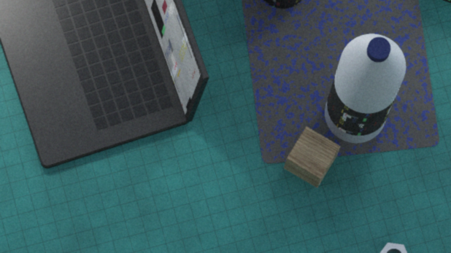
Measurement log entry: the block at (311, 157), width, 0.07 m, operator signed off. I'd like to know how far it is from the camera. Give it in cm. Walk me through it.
Physical size = 7.0 cm (given)
Endpoints: (294, 146), (328, 167)
Size in pixels = sqrt((328 - 294)**2 + (167 - 146)**2) = 40 px
Focal length ~ 2320 px
Depth = focal length * physical size / size in pixels = 2320 * 7.0 / 40 = 406.0 cm
